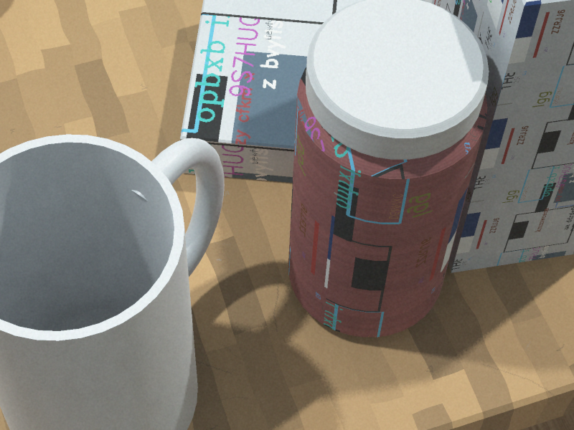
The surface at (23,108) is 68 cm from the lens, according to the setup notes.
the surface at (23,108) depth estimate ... 68 cm
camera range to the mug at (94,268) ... 58 cm
